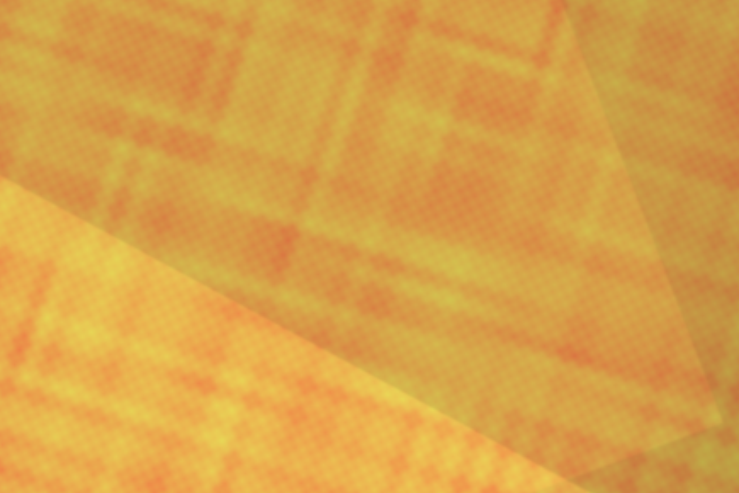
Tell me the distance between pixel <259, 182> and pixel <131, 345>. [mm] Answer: Approximately 32 mm
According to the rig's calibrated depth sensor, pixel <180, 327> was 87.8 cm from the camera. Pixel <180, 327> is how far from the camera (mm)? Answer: 878 mm
